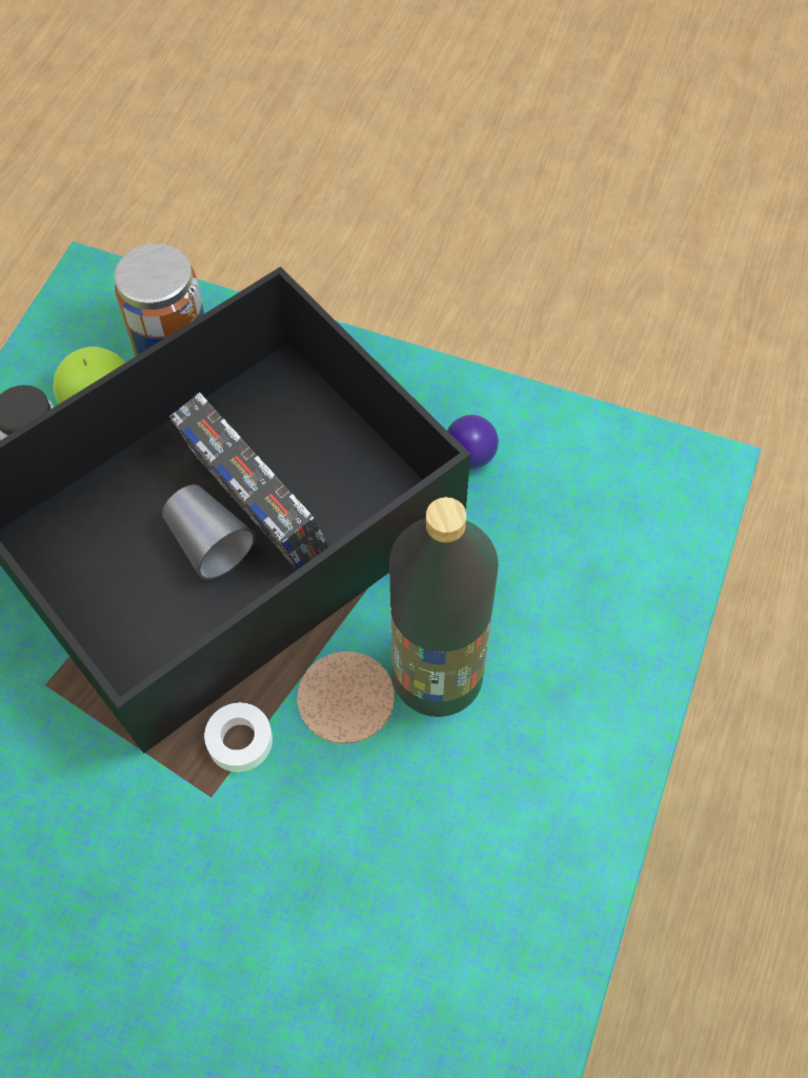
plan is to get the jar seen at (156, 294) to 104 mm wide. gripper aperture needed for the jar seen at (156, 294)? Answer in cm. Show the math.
Distance ~ 126.4 cm
Edges: (120, 306), (197, 282)
Span in pixels = sqrt((197 - 120)**2 + (306 - 282)**2) = 81 px
Focal length ~ 1250 px
True span = distance * span in pixels / focal length = 126.4 * 81 / 1250 = 8.2 cm
